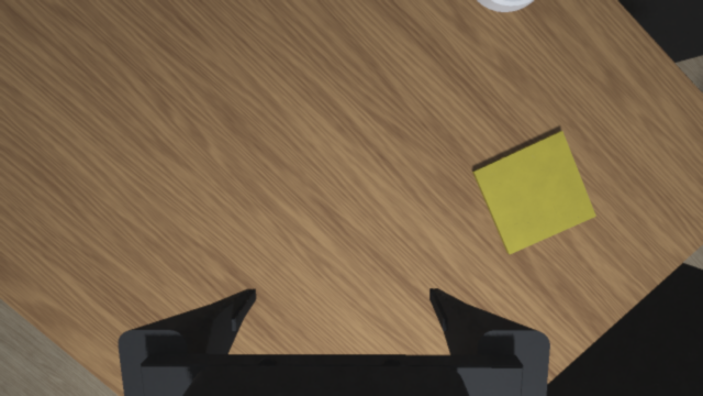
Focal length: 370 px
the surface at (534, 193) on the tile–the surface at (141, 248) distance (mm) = 455
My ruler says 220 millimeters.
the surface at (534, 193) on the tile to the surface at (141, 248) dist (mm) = 220
